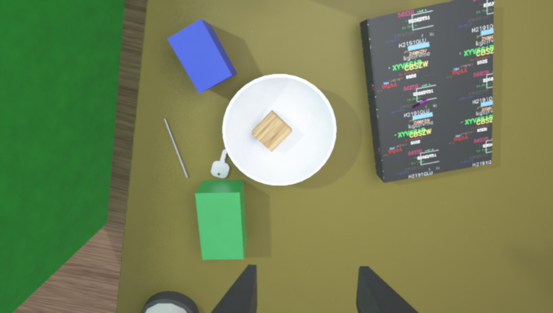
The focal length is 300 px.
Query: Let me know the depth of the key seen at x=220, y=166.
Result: 16.2 inches.
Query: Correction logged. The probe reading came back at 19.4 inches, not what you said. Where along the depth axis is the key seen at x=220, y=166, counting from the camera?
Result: 19.4 inches.
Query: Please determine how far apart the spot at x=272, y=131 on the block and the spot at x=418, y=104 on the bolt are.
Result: 8.3 inches.
